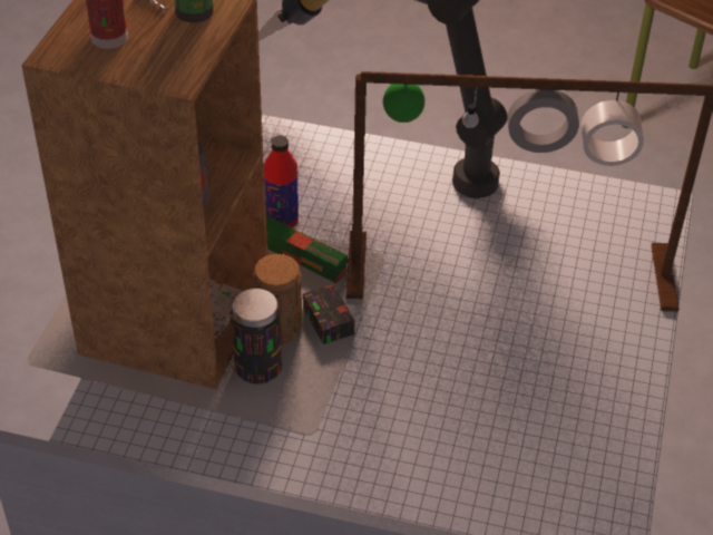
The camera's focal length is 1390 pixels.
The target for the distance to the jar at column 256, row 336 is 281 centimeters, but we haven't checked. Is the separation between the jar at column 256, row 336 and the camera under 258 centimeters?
yes
